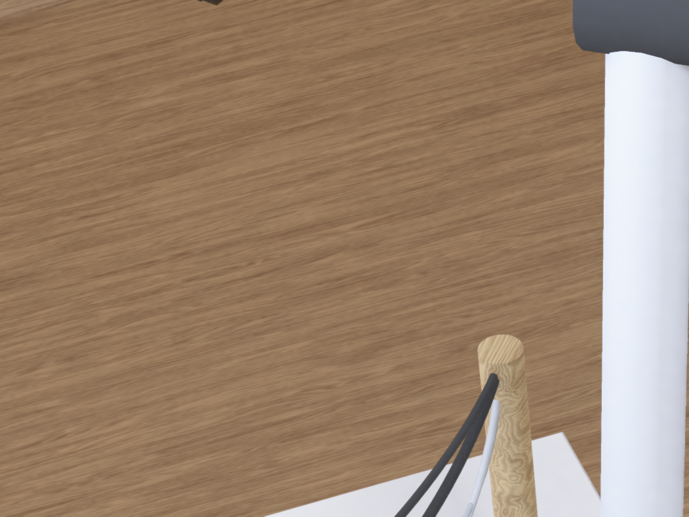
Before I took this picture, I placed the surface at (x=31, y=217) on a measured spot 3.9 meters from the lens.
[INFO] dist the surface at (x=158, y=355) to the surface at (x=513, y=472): 1.7 meters
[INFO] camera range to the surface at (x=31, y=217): 3.9 meters
